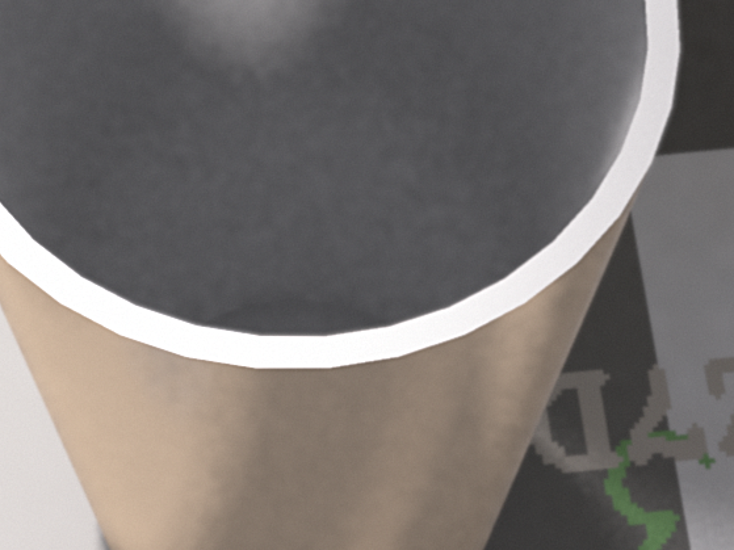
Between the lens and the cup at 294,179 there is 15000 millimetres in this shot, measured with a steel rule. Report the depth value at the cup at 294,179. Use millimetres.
It looks closer to 373 millimetres, so I'd double-check that 15000 millimetres.

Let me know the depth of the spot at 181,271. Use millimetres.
381 millimetres

